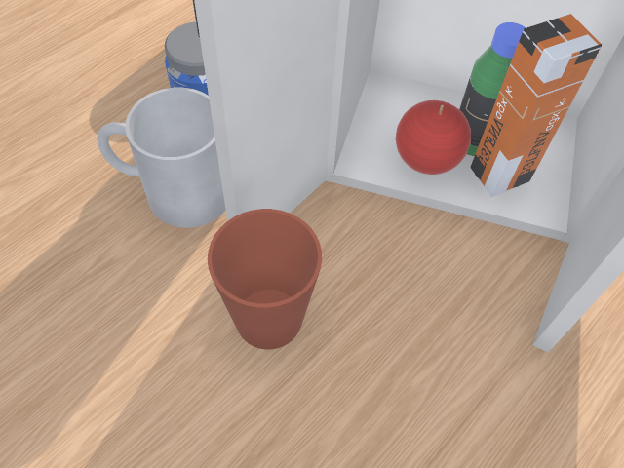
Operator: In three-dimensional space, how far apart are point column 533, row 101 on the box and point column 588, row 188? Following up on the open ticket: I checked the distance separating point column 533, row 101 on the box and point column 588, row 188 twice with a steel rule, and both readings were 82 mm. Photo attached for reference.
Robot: 82 mm
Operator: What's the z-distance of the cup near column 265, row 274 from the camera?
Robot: 407 mm
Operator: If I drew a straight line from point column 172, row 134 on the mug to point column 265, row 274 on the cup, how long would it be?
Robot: 126 mm
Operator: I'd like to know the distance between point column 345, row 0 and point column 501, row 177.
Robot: 174 mm
